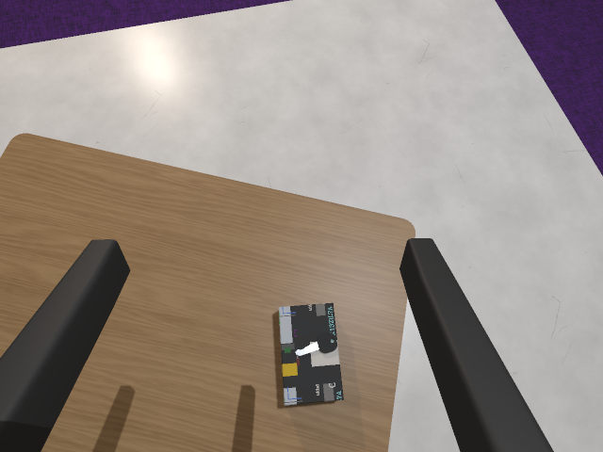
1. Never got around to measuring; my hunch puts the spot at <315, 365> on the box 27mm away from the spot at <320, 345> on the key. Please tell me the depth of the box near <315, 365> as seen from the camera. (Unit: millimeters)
346
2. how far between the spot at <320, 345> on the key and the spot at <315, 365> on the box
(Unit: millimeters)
20
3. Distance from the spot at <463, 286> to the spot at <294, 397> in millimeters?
218
